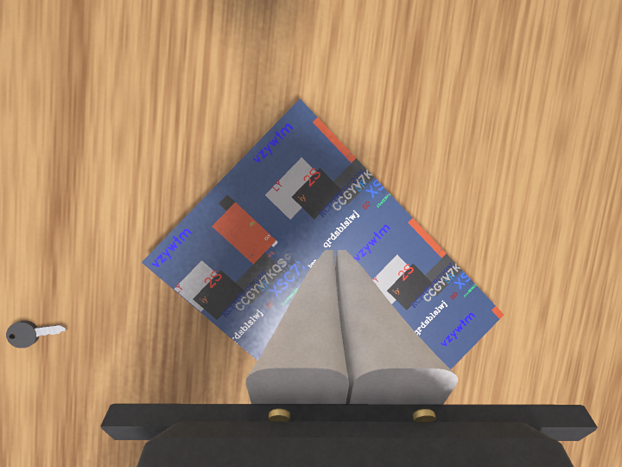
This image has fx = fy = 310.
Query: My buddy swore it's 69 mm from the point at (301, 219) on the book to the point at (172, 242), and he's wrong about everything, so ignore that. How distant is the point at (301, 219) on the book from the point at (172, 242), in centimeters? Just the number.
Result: 9.2
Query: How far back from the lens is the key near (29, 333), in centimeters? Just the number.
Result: 22.5
